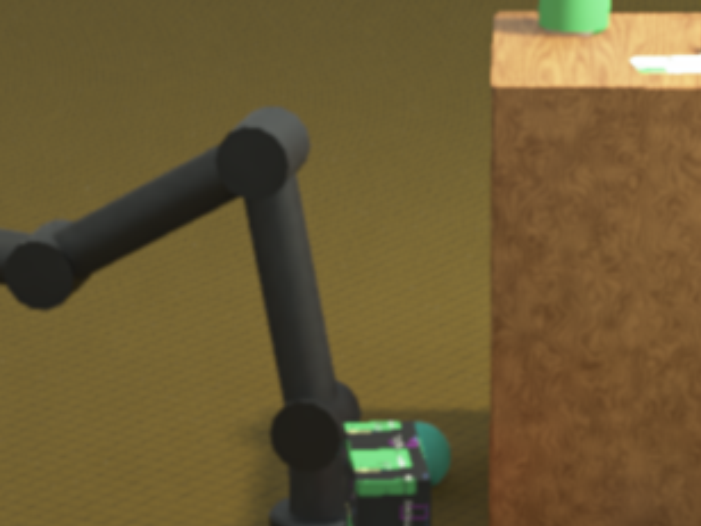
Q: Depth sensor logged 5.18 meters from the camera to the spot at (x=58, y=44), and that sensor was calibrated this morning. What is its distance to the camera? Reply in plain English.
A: The depth of the spot at (x=58, y=44) is 5.18 meters.
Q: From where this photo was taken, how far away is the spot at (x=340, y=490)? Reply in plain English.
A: Measured from the camera, the spot at (x=340, y=490) is 3.25 meters away.
